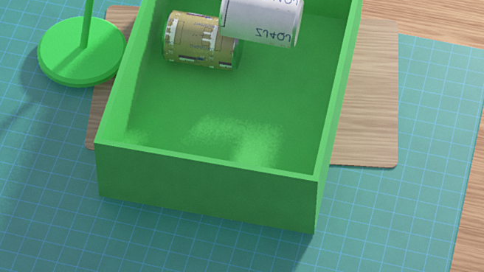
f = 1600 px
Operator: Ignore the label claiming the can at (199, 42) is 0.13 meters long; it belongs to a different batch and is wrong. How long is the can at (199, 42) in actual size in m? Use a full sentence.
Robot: The span of the can at (199, 42) along its longest direction is 0.12 meters.
